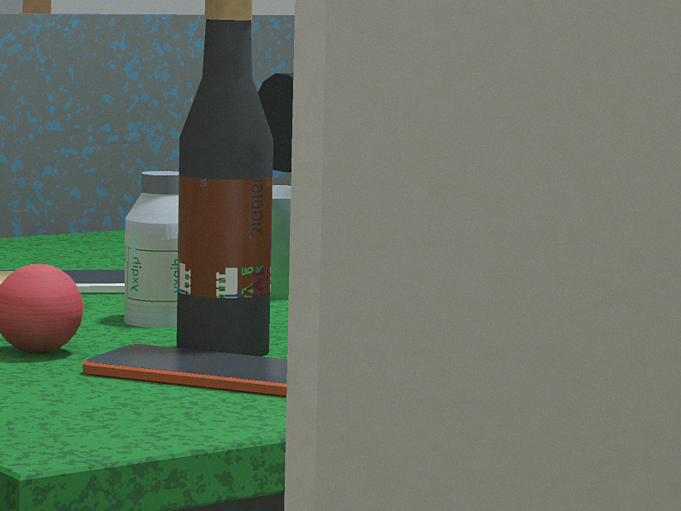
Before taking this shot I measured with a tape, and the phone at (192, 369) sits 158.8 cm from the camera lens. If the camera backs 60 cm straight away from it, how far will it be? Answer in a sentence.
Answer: Going by the figure you gave, it's 218.8 cm.
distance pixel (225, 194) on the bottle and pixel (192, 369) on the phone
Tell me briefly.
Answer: 15.8 cm
